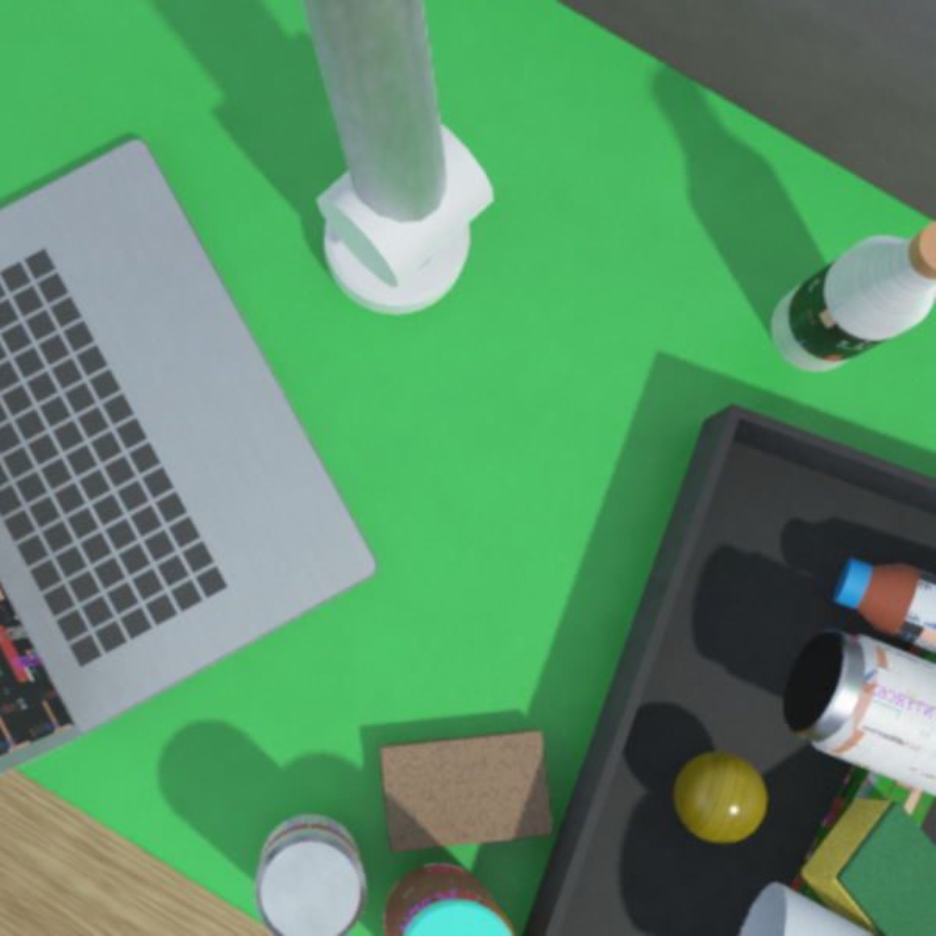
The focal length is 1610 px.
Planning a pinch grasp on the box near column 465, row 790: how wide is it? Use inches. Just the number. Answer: 2.7
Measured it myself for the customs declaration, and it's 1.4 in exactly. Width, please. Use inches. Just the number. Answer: 1.4
